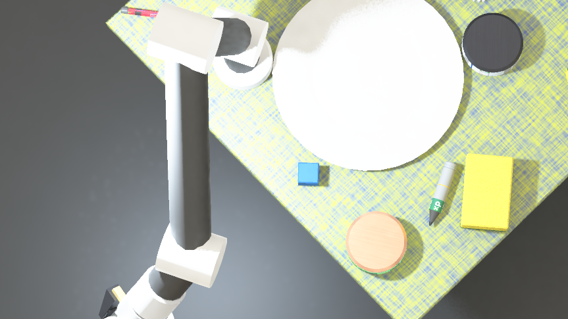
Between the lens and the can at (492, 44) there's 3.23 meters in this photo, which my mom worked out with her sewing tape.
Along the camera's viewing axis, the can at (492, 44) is 3.23 meters out.
